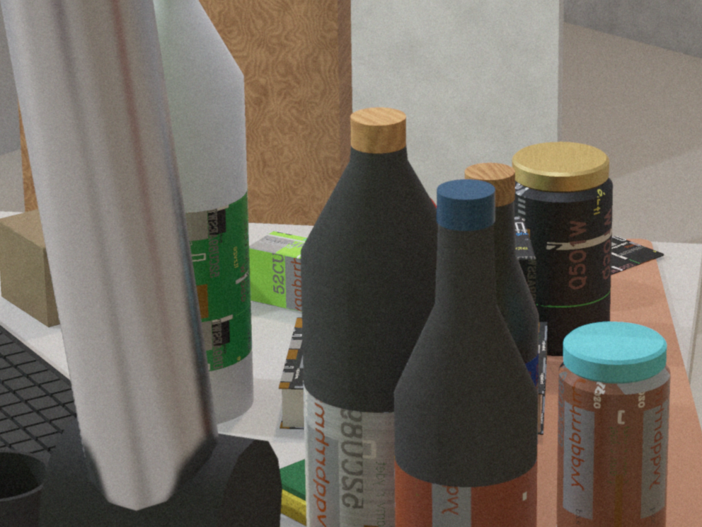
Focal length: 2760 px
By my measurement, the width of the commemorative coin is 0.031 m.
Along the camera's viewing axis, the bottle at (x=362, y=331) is 1.49 m out.
